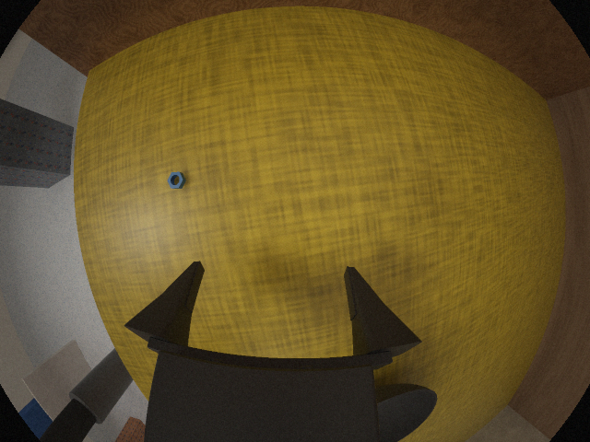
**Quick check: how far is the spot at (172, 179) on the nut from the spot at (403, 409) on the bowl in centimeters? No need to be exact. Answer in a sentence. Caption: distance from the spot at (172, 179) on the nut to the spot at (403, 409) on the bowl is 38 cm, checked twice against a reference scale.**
As the crow flies, the spot at (172, 179) on the nut to the spot at (403, 409) on the bowl is 38 cm.

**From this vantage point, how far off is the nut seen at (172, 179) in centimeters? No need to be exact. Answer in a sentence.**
Seen from the camera, the nut seen at (172, 179) lies at a depth of 15 cm.

